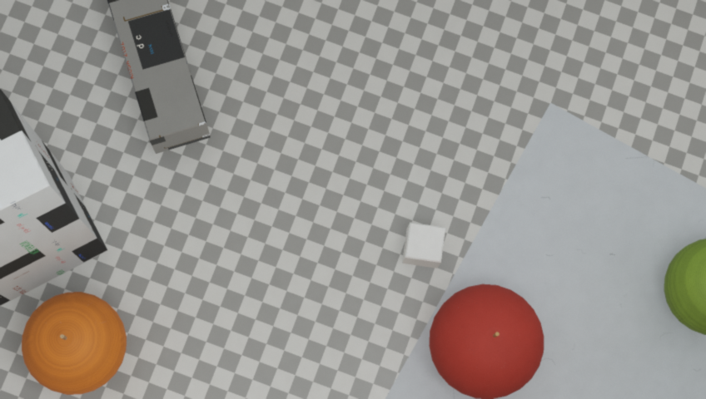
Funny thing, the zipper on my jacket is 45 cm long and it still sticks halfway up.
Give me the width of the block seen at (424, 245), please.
3 cm
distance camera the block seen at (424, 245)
82 cm
